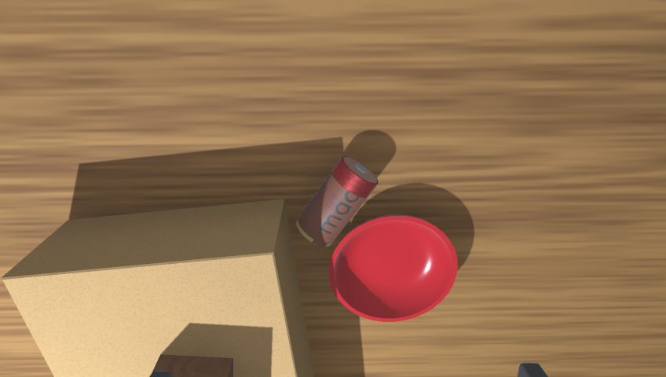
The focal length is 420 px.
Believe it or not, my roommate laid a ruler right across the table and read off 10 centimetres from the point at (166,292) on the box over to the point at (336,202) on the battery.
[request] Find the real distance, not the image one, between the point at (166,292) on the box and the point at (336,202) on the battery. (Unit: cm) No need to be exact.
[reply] 10 centimetres.
